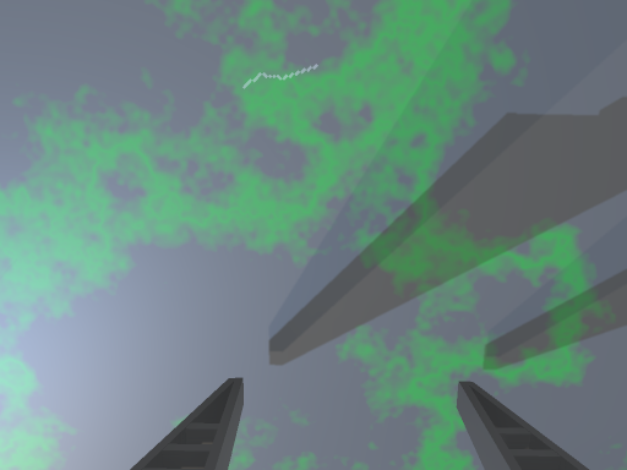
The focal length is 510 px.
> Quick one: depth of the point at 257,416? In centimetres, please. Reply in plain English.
15 centimeters or so.
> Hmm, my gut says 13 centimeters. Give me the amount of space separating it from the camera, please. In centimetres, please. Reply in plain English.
Maybe 15 centimeters.
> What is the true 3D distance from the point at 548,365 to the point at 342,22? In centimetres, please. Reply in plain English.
Straight line: 11 centimeters.
